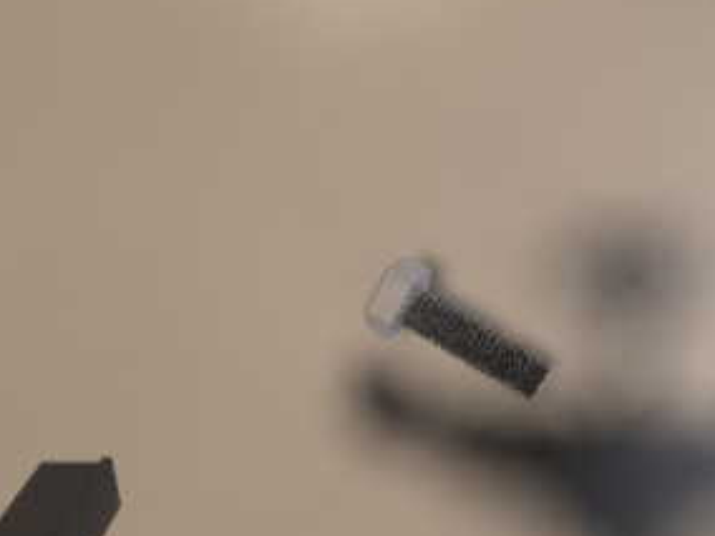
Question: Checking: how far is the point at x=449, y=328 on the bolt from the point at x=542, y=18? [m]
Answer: 0.072

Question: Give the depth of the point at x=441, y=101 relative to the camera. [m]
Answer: 0.187

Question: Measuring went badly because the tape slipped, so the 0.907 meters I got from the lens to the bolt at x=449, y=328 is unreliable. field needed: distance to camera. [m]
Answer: 0.175

